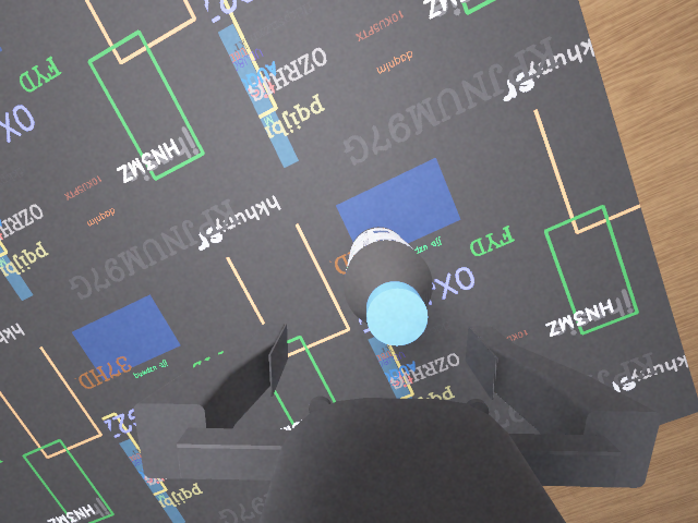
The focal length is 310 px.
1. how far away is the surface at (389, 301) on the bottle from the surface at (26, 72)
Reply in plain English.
From the surface at (389, 301) on the bottle to the surface at (26, 72) it is 0.427 metres.
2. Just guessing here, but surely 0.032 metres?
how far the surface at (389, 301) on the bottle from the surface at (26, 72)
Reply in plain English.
A string stretched from the surface at (389, 301) on the bottle to the surface at (26, 72) would measure 0.427 metres.
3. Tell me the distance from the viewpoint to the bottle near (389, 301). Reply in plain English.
The camera is separated from the bottle near (389, 301) by 0.152 metres.
